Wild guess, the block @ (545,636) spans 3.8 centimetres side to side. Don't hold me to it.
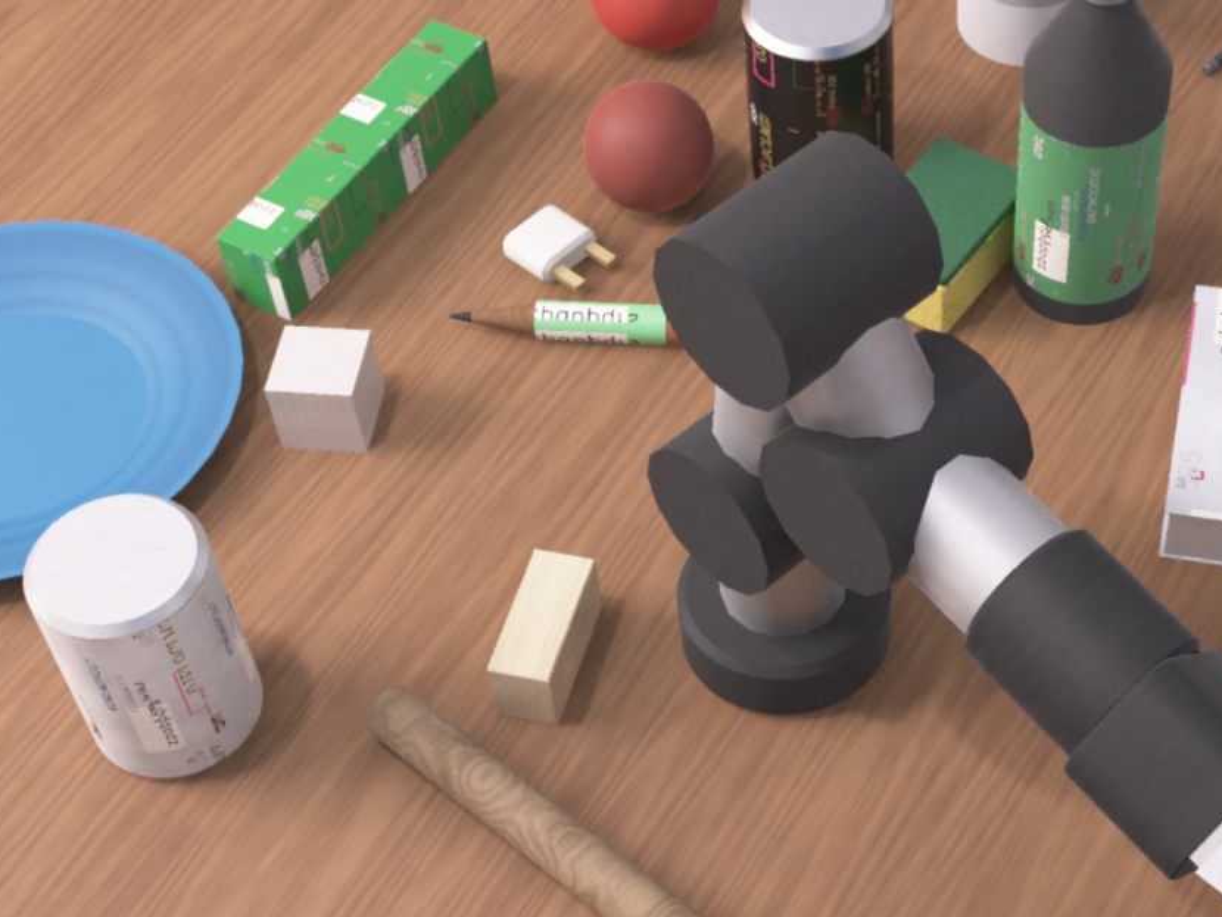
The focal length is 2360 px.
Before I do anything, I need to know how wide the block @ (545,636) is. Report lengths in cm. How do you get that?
Distance ≈ 102.7 cm
Endpoints: (506, 621), (585, 651)
Span in the image = √((585 - 506)² + (651 - 621)²) = 85 px
Real span = distance · span in the image / focal length = 102.7 · 85 / 2360 = 3.7 cm
